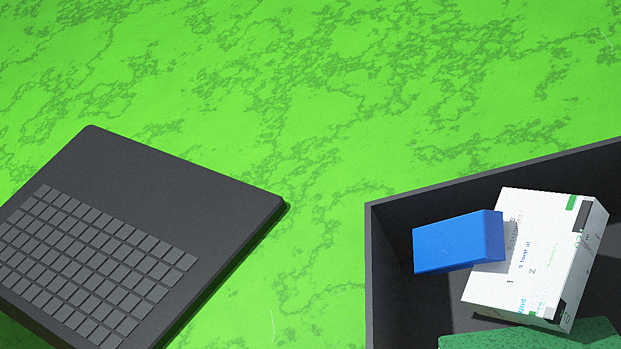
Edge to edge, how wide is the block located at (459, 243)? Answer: 3.5 cm
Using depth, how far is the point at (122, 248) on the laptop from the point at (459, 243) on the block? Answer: 37.4 cm
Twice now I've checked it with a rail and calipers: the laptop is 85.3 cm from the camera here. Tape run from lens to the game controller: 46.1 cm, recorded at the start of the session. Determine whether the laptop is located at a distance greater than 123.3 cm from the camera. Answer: No
